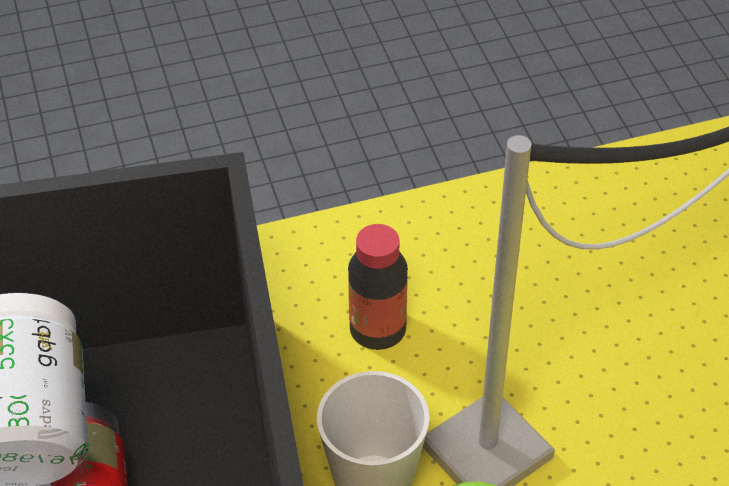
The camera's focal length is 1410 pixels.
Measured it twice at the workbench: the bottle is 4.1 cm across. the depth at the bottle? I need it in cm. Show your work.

Actual size ~ 4.1 cm (your figure)
Endpoints: (348, 286), (406, 286)
Apparent size = 406 - 348 = 58 px
Distance from the camera = focal length * actual size / apparent size = 1410 * 4.1 / 58 = 99.7 cm
